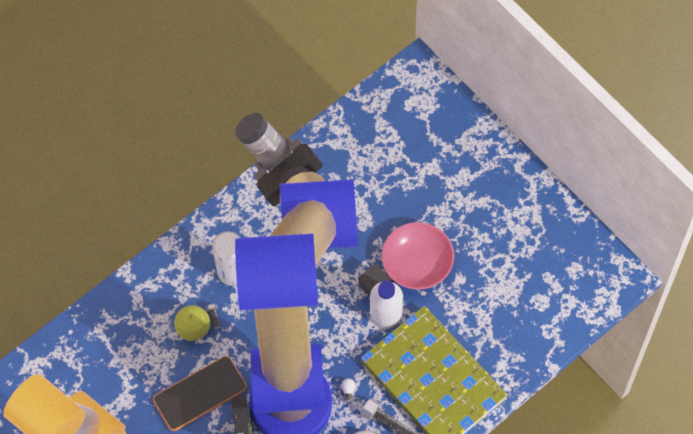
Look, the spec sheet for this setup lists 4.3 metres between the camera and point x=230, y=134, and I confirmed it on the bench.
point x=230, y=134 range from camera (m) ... 4.3
